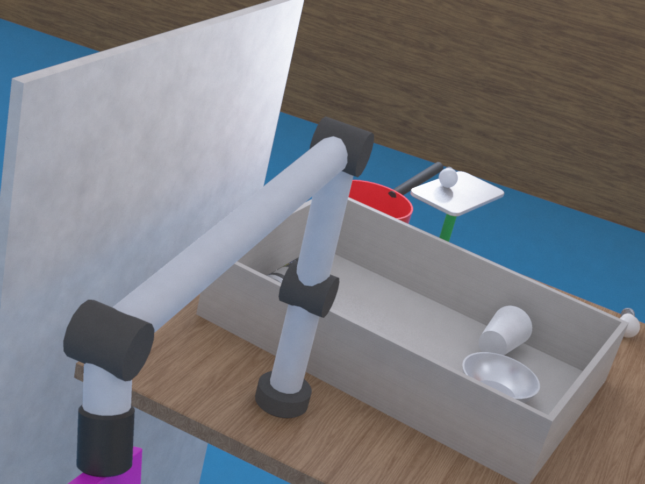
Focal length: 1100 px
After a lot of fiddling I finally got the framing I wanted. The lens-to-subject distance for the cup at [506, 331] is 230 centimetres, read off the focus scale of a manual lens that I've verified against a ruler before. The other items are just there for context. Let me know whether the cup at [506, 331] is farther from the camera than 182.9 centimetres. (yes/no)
Yes
